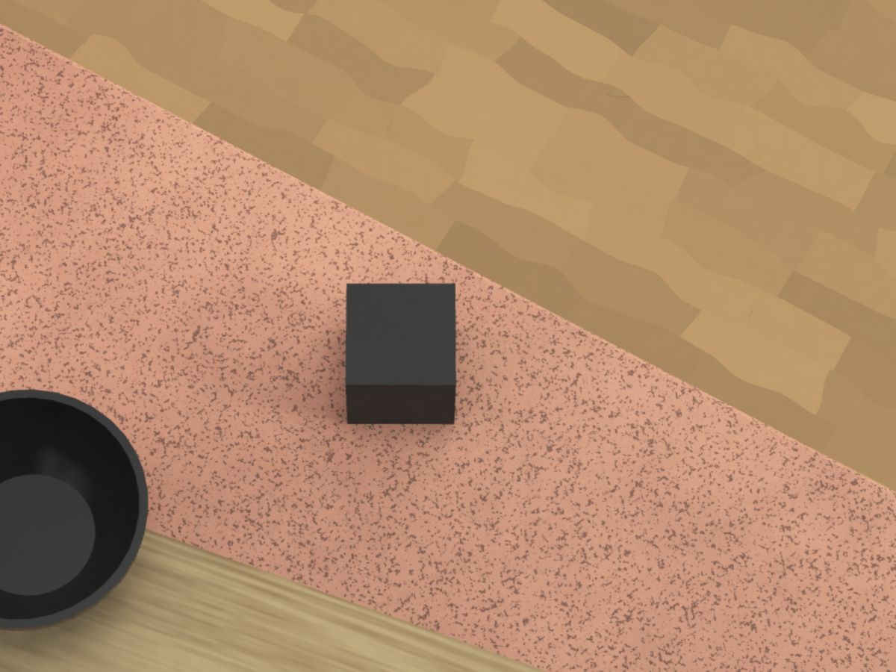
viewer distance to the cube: 105.5 centimetres
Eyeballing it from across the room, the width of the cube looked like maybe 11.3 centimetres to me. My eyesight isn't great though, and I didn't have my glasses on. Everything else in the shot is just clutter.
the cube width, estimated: 3.7 centimetres
